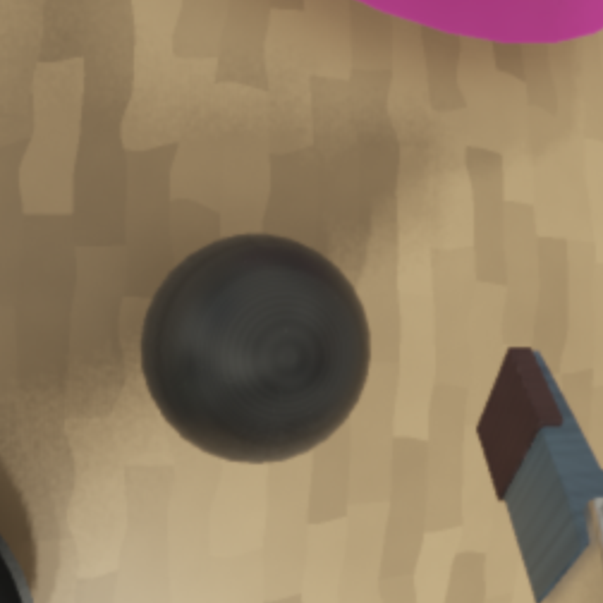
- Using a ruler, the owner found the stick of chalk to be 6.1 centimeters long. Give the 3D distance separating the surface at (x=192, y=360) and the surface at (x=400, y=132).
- 11.2 centimeters
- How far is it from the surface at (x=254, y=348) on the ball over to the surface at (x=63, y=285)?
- Roughly 7.1 centimeters in a straight line.
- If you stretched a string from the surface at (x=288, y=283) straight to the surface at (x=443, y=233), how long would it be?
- Around 8.9 centimeters, point to point.
